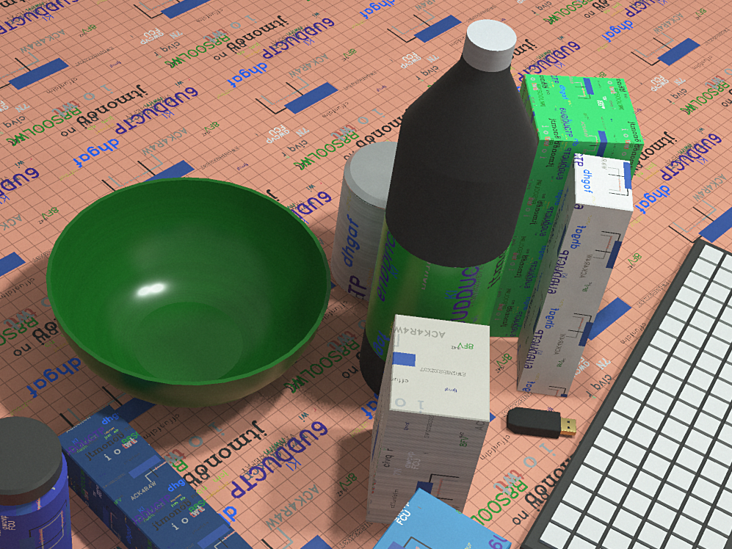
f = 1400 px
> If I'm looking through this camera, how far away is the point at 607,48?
53.3 inches
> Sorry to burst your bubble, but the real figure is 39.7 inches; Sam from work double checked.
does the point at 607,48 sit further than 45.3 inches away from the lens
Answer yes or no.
no
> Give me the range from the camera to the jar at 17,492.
23.4 inches
